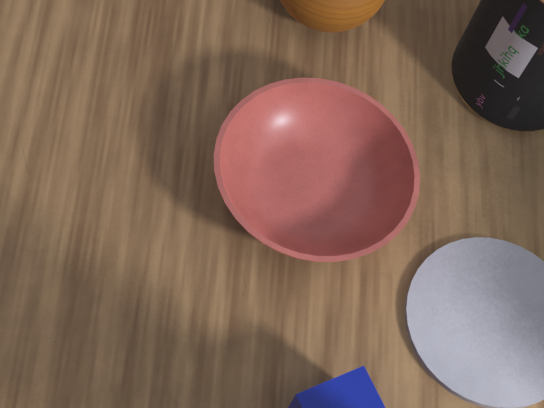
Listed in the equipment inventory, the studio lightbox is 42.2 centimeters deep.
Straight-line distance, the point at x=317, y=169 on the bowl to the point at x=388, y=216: 4.8 centimeters.
